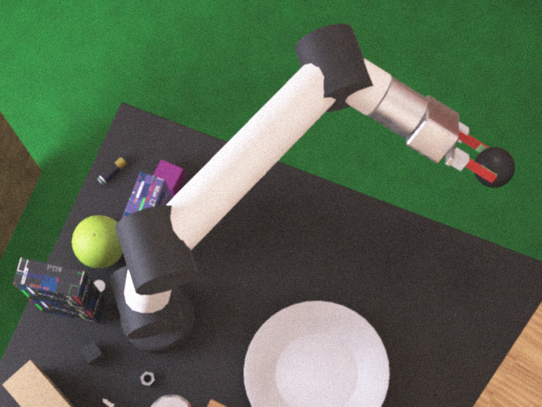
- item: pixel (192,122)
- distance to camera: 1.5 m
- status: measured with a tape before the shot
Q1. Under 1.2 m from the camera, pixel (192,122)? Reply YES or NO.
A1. NO

